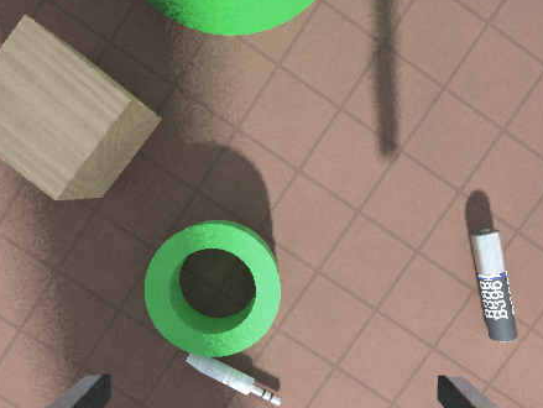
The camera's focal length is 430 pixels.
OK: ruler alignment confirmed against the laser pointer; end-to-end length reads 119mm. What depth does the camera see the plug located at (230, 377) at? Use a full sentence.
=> Along the camera's viewing axis, the plug located at (230, 377) is 169mm out.
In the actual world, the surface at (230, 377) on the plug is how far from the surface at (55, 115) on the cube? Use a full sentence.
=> The 3D distance between the surface at (230, 377) on the plug and the surface at (55, 115) on the cube comes to 115mm.
